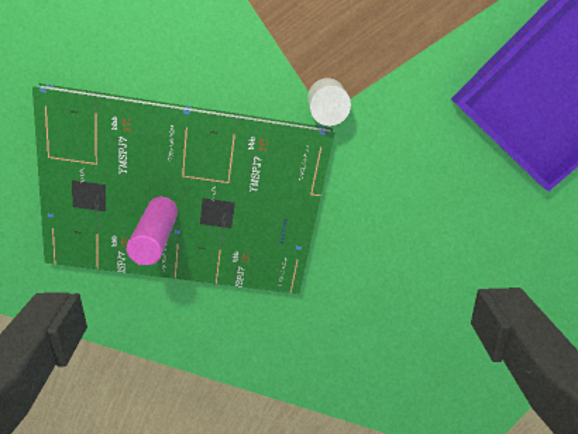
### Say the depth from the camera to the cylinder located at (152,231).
Roughly 13.3 inches.

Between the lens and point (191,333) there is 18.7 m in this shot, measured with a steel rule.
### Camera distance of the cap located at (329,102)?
I'd estimate 13.5 inches.

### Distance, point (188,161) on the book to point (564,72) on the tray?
It's about 11.8 inches.

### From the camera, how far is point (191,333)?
It looks closer to 18.7 inches, so I'd double-check that 18.7 m.

